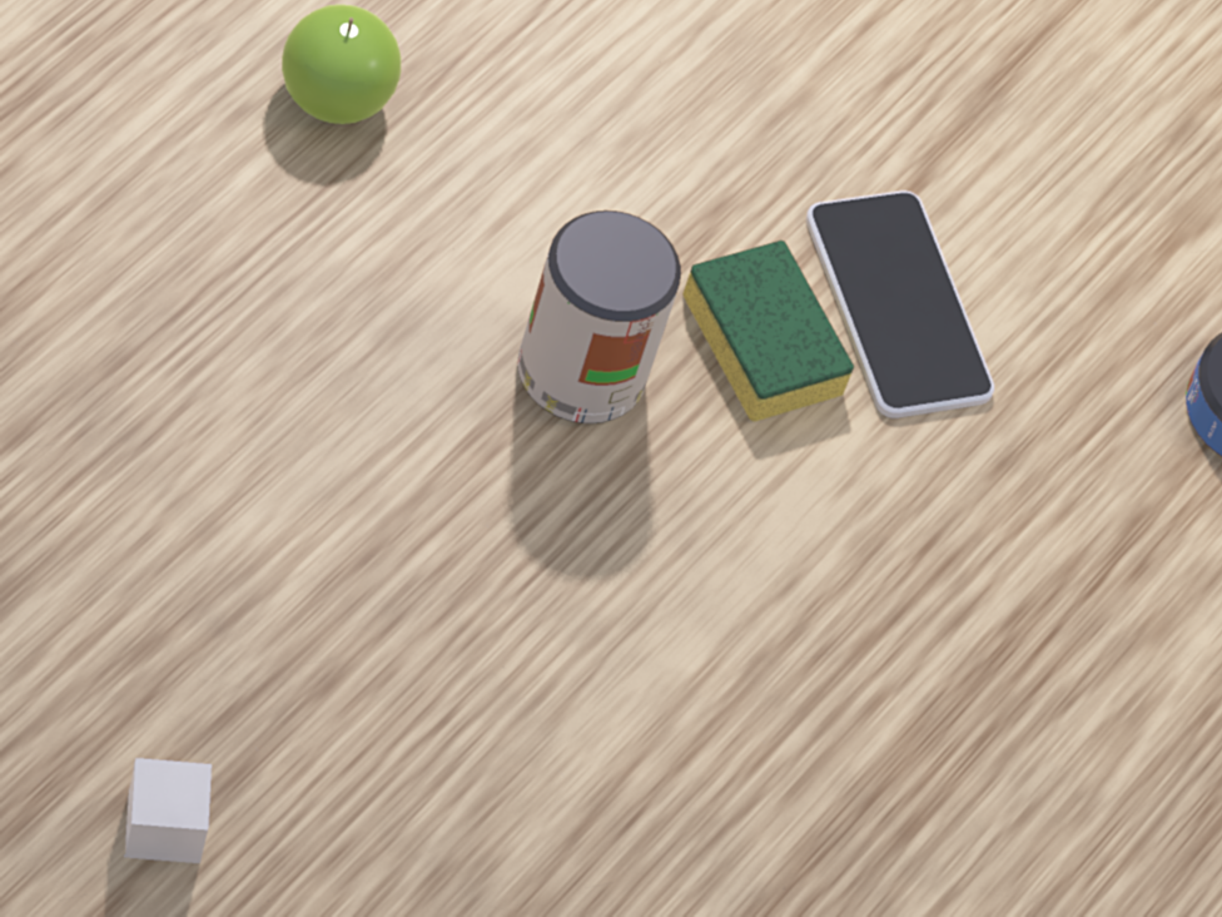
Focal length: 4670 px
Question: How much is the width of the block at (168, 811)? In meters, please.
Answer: 0.04

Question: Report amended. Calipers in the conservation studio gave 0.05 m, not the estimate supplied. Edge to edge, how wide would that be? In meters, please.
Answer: 0.05

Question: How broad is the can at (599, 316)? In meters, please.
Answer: 0.09

